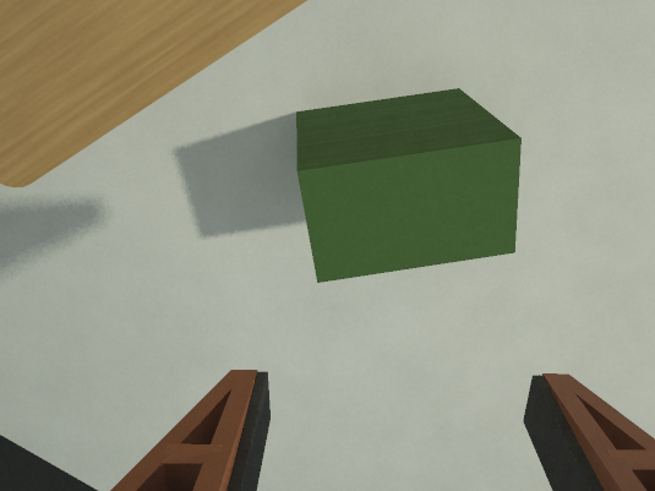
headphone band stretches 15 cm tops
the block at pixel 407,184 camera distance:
18 cm
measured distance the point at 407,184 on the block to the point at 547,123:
11.9 cm
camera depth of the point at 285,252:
28.3 cm
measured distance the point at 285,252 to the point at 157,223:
7.1 cm
